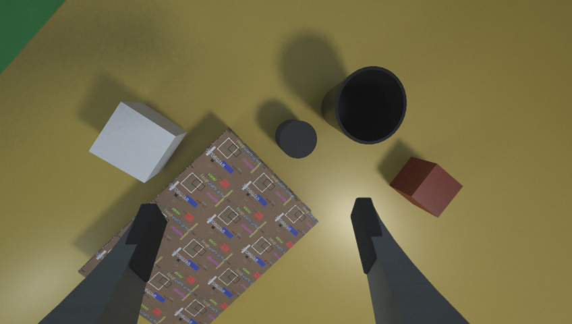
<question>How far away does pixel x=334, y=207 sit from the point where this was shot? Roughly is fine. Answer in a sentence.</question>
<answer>The range from the camera to pixel x=334, y=207 is 34 centimetres.</answer>
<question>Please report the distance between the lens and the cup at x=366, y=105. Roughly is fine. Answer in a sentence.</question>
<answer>The camera is separated from the cup at x=366, y=105 by 30 centimetres.</answer>
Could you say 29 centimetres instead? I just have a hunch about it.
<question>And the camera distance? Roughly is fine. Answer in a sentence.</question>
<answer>The camera sees the cup at x=366, y=105 at a depth of 30 centimetres.</answer>
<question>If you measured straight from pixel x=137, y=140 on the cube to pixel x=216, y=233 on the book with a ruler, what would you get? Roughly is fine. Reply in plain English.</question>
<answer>Straight-line distance, pixel x=137, y=140 on the cube to pixel x=216, y=233 on the book: 12 centimetres.</answer>
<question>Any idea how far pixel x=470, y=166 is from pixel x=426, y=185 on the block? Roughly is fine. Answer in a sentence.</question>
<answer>Between pixel x=426, y=185 on the block and pixel x=470, y=166, the distance is 11 centimetres.</answer>
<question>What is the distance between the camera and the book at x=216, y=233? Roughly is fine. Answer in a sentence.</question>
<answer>The book at x=216, y=233 is at a depth of 28 centimetres.</answer>
